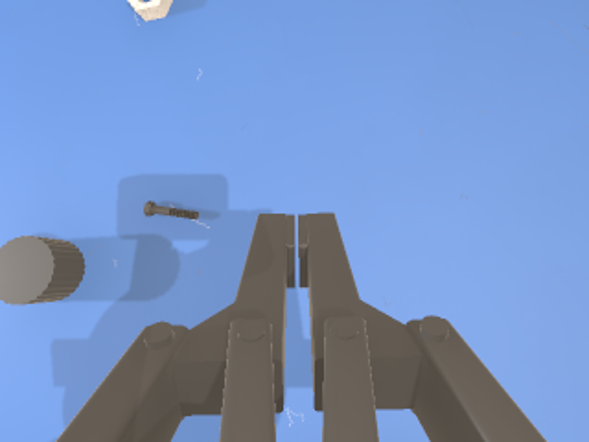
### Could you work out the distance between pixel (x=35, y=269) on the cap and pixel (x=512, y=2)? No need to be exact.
Roughly 26 cm.

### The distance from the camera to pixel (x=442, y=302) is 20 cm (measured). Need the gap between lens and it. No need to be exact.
20 cm.

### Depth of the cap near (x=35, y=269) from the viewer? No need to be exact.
Roughly 19 cm.

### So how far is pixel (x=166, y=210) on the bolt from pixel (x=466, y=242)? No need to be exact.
Roughly 15 cm.

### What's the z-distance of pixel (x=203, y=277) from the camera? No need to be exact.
Roughly 21 cm.

